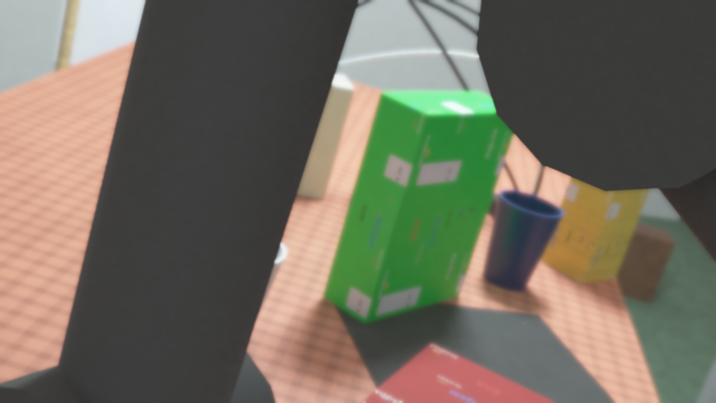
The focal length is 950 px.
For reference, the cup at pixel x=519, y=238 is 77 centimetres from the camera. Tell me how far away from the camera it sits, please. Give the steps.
Depth = 77.0 cm (your figure)
No estimate is needed, so the answer is 77.0 cm.
